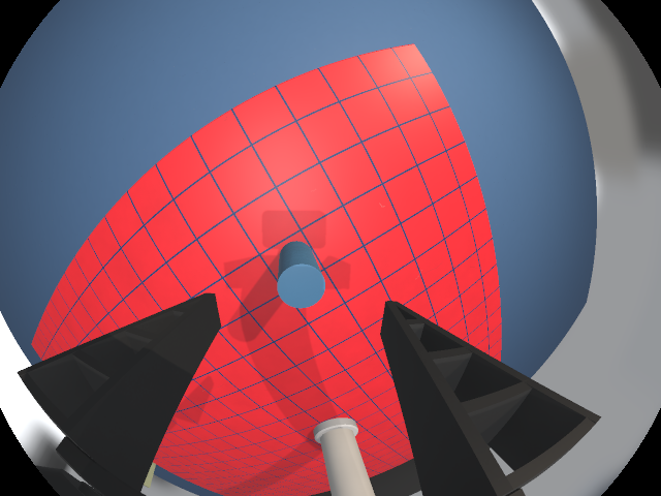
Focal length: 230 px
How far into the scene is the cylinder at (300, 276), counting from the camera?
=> 18.1 centimetres
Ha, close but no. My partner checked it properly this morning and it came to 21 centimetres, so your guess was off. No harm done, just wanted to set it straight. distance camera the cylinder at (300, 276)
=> 21 centimetres
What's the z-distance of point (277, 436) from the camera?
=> 40.2 centimetres
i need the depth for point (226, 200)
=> 26.8 centimetres
